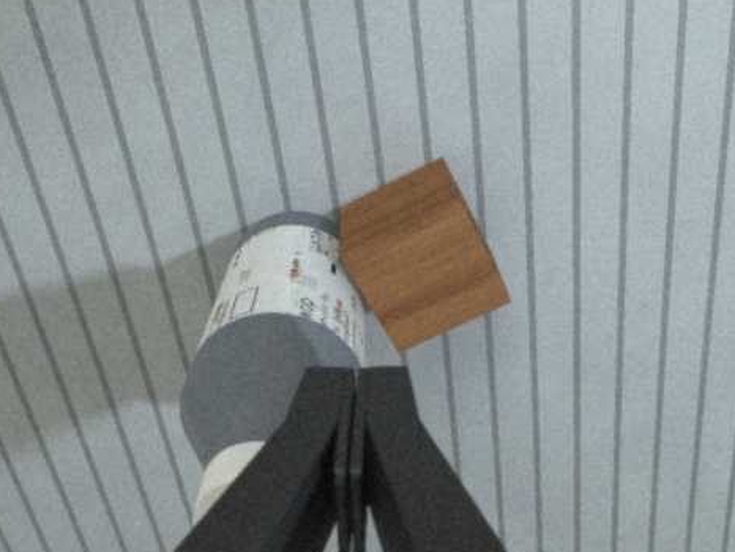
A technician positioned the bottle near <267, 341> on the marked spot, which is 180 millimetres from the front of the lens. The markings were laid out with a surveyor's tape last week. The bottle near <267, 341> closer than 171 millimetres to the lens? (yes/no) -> no
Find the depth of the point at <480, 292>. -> approximately 226 millimetres
